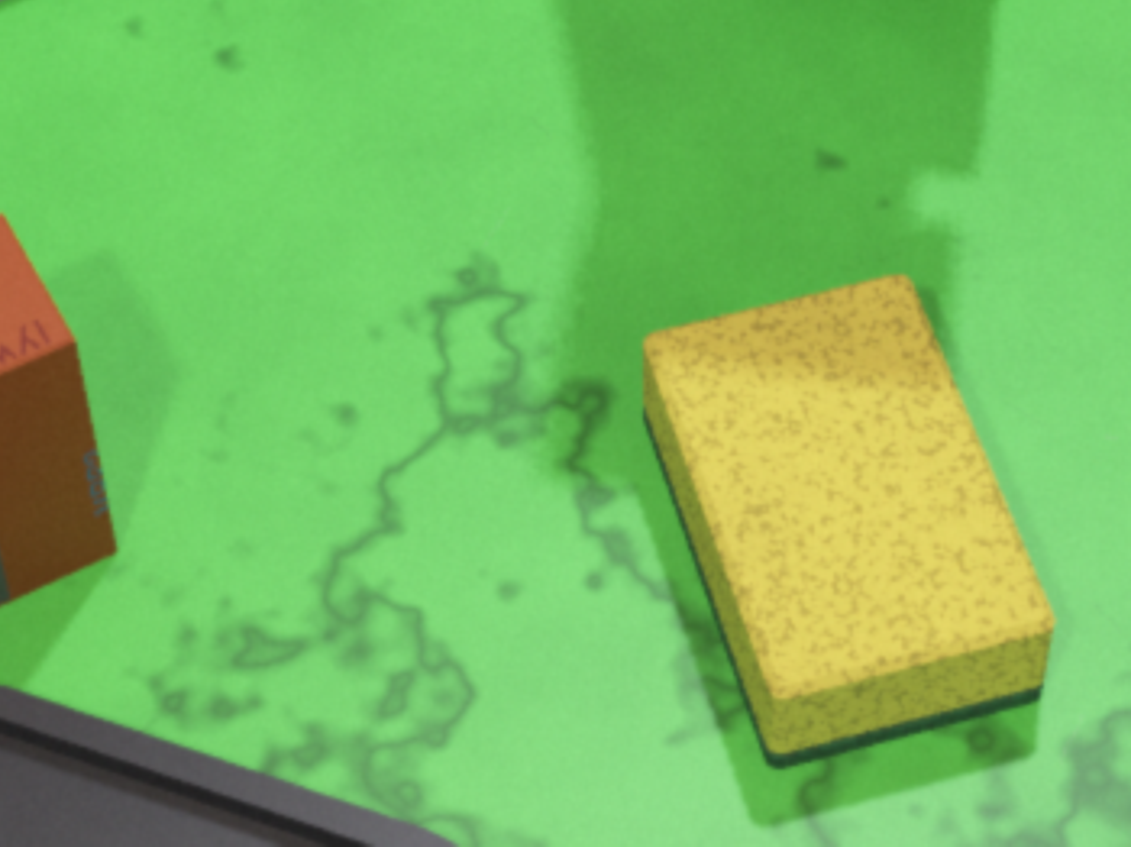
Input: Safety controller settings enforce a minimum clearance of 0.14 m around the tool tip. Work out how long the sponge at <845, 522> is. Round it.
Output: Approx. 0.1 m
